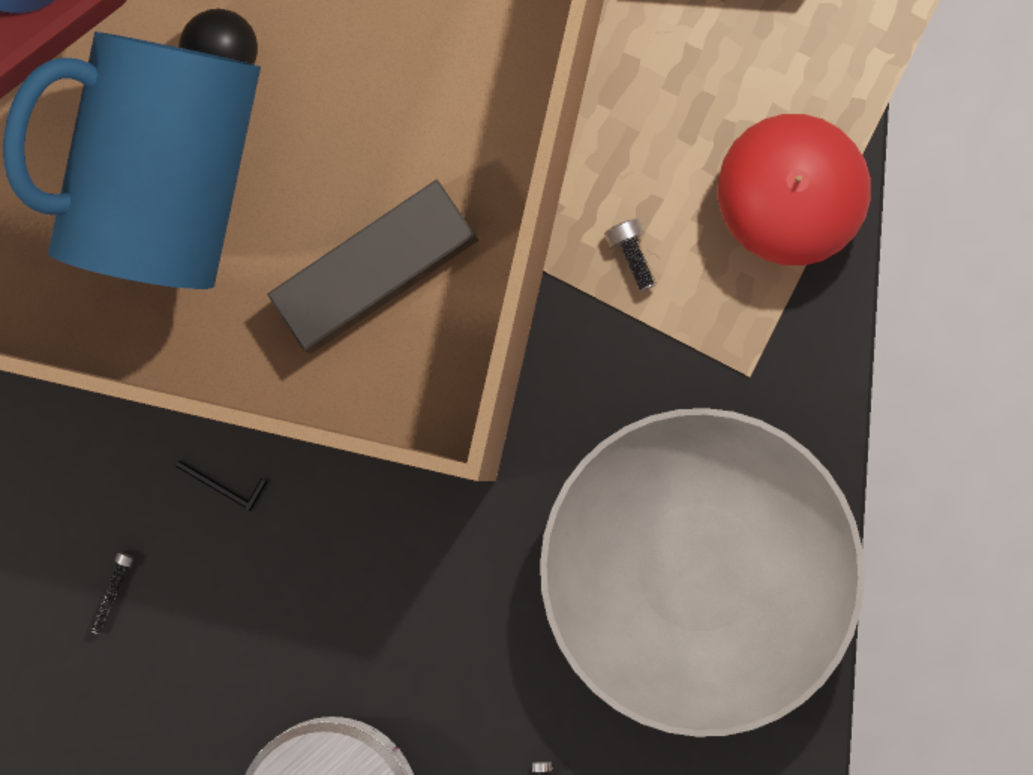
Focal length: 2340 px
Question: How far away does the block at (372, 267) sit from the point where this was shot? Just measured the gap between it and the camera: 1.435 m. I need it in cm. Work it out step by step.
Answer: Distance ≈ 143.5 cm (from the question)
No estimate is needed, so the answer is 143.5 cm.
